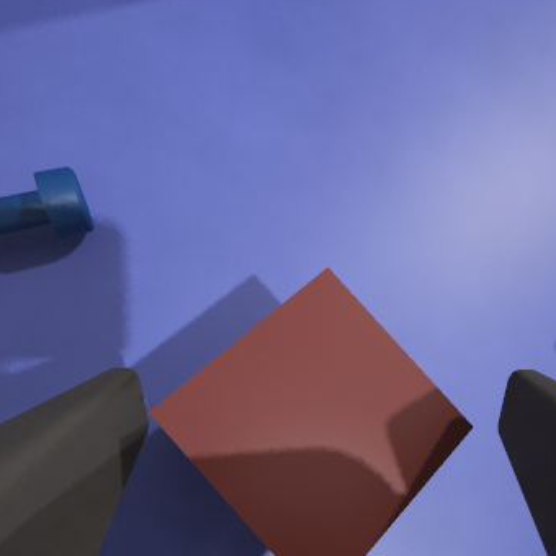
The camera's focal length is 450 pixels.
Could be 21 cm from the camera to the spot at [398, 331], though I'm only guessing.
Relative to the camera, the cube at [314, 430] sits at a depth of 9 cm.
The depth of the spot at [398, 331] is 15.5 cm.
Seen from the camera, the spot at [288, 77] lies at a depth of 18.9 cm.
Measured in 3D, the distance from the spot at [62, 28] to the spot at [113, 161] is 5.5 cm.
